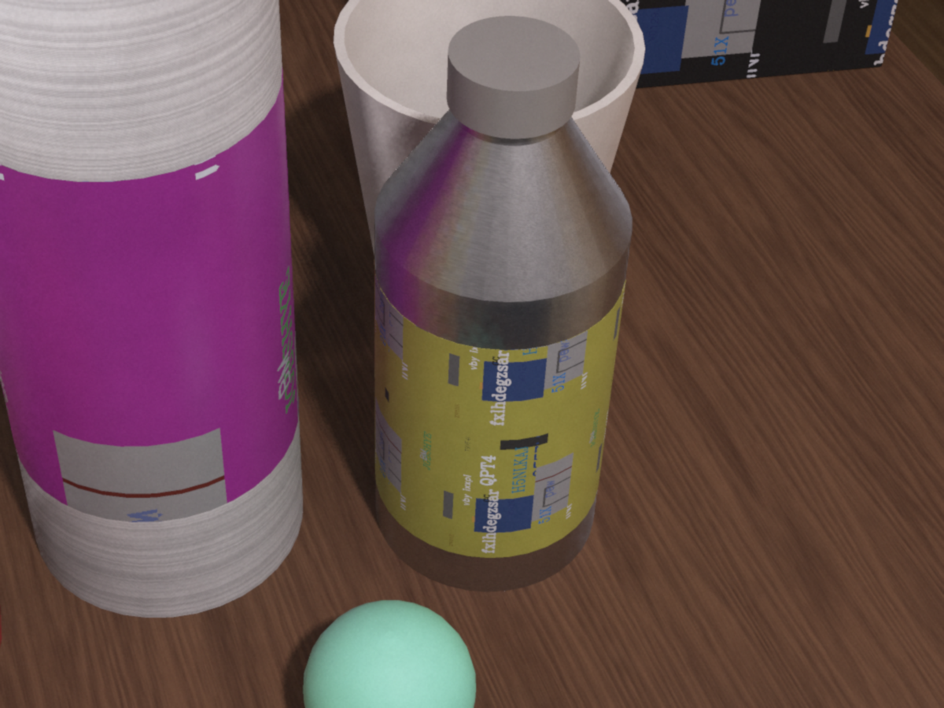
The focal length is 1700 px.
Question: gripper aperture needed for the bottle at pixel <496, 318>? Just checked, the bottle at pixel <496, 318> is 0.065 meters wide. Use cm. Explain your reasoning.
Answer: True size = 6.5 cm, as given
No estimate is needed, so the answer is 6.5 cm.
